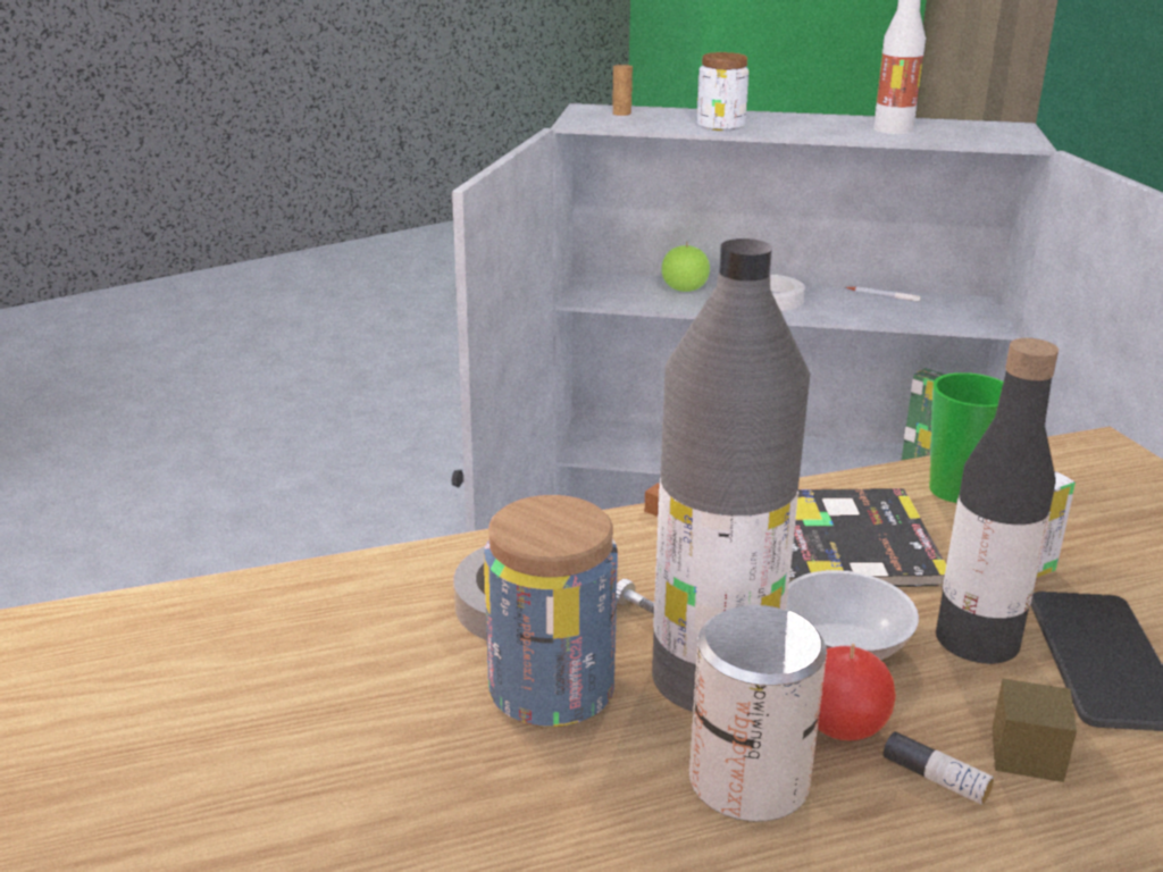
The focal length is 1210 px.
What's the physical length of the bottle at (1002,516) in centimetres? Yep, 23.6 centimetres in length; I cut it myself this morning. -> 23.6
